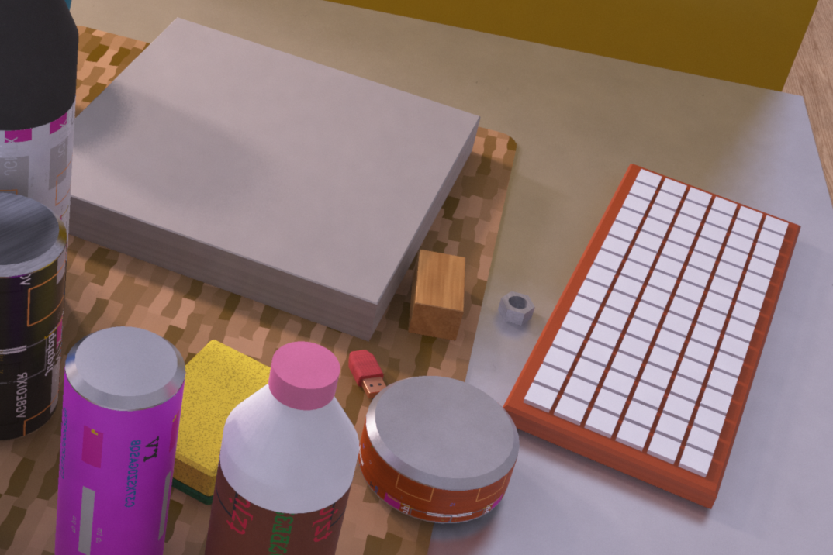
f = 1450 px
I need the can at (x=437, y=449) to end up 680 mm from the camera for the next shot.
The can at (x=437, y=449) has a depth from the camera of 773 mm.
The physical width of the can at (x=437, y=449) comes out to 83 mm.
